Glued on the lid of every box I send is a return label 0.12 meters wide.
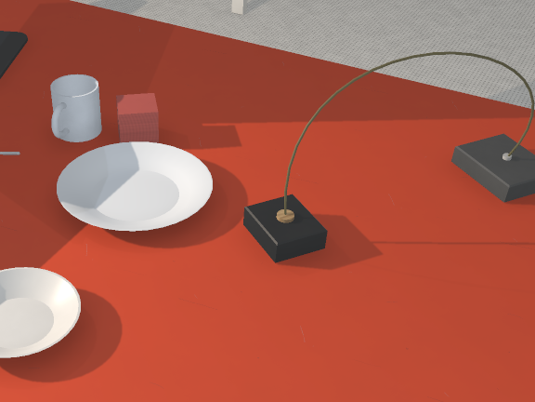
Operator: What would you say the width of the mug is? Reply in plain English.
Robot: The physical width of the mug comes out to 0.076 meters.
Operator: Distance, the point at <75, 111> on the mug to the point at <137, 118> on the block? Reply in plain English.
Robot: The segment joining the point at <75, 111> on the mug and the point at <137, 118> on the block has a length of 0.098 meters.
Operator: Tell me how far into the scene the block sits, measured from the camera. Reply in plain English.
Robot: Along the camera's viewing axis, the block is 1.212 meters out.
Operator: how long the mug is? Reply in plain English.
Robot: The true length of the mug, not its pixel size, is 0.11 meters.
